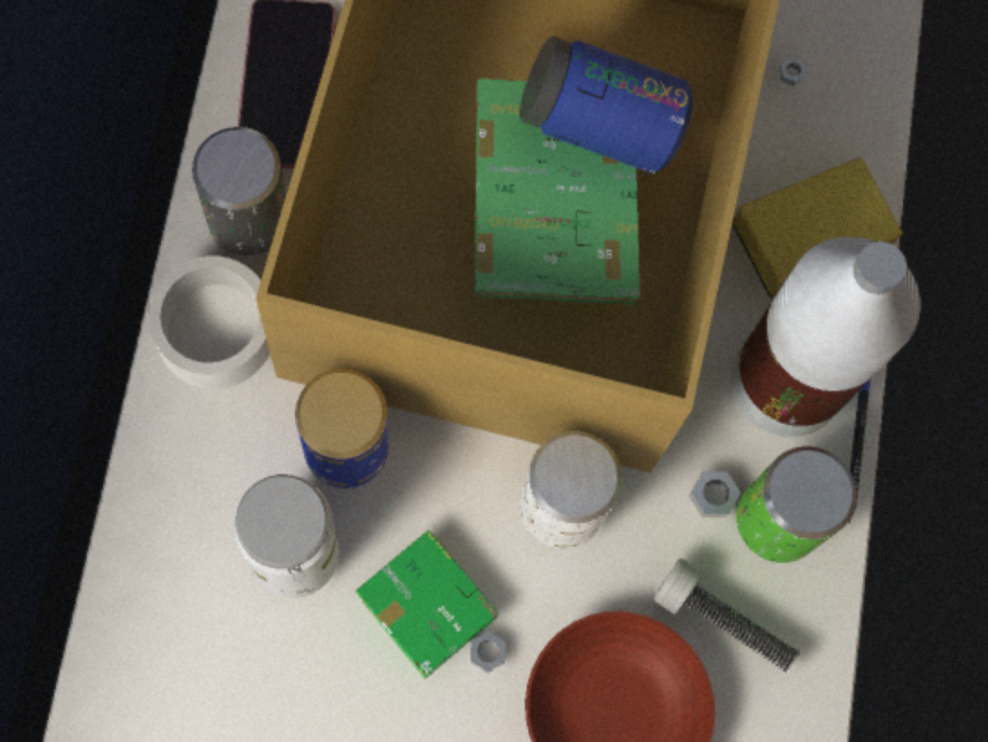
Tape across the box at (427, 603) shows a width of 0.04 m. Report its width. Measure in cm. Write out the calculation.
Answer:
Real size = 4.0 cm, as given
So the width is 4.0 cm.
